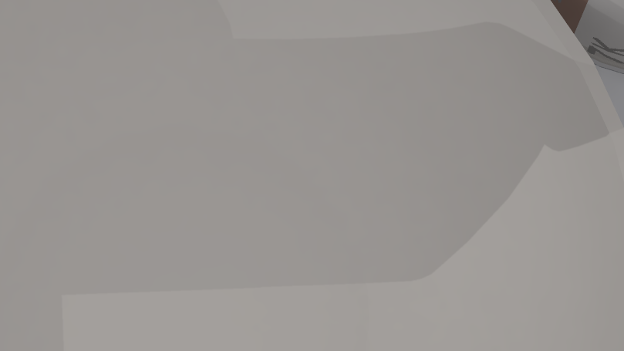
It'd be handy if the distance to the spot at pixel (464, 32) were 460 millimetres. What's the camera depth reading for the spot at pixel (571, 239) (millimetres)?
479 millimetres
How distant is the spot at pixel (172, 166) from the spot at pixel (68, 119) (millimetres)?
24 millimetres
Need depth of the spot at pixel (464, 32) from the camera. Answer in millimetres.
487 millimetres
